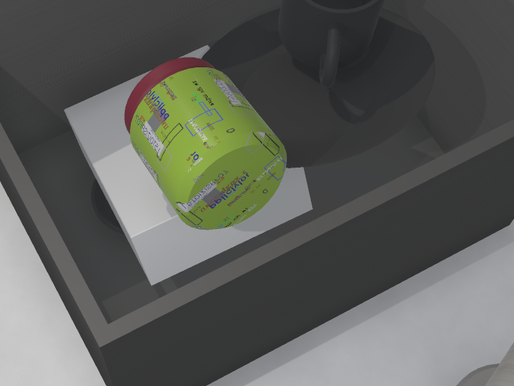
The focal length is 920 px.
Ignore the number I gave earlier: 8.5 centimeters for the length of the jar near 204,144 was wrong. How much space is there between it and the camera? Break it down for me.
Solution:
True size ≈ 12.6 cm
Edges: (155, 67), (253, 214)
Apparent size = √((253 - 155)² + (214 - 67)²) = 177 px
Distance = focal length × true size / apparent size = 920 × 12.6 / 177 = 65.5 cm
